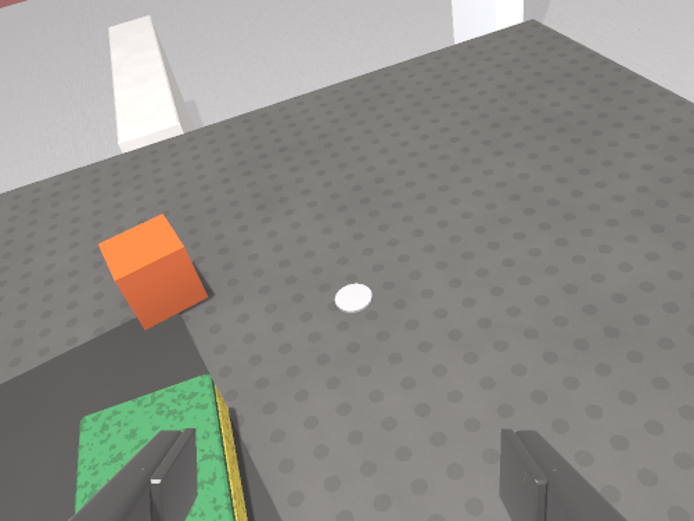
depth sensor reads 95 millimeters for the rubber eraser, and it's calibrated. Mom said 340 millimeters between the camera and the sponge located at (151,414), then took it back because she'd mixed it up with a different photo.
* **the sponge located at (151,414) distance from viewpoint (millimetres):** 249
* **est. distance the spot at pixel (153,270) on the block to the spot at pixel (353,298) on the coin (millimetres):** 105
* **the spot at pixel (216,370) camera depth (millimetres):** 298
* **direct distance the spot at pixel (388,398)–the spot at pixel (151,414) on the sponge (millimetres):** 102
